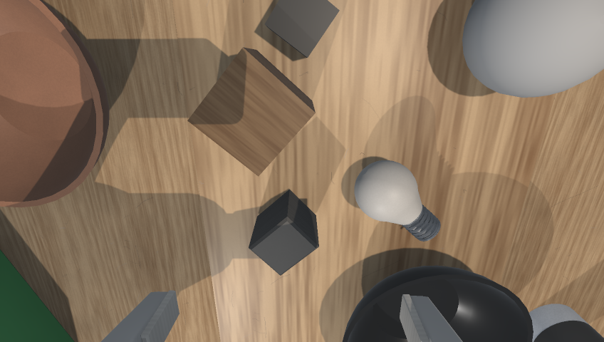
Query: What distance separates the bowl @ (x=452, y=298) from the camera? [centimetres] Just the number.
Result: 20.7
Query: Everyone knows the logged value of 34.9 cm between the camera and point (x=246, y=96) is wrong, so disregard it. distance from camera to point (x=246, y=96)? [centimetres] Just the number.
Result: 12.3
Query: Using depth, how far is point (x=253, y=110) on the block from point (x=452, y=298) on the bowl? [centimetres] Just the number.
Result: 18.9
